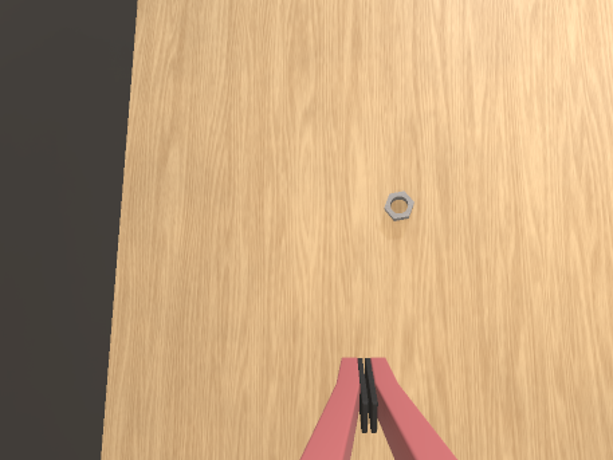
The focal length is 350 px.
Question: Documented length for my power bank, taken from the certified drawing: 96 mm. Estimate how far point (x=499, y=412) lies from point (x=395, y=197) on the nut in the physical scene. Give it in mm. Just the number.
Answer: 167

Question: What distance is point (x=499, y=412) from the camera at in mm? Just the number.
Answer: 224

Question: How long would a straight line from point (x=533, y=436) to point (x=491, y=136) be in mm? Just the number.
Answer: 214

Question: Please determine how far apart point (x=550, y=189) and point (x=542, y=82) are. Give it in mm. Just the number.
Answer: 83

